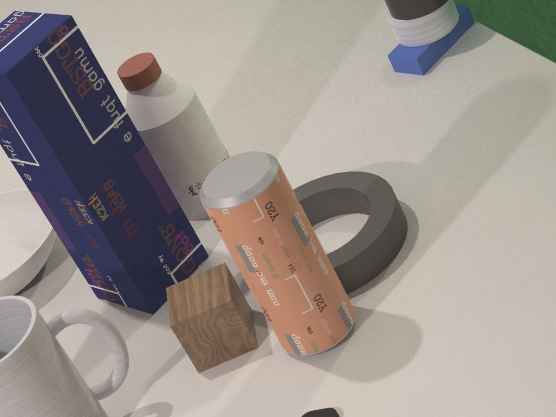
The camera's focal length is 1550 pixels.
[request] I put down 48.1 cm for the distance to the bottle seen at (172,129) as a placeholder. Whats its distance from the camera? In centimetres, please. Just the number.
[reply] 113.4
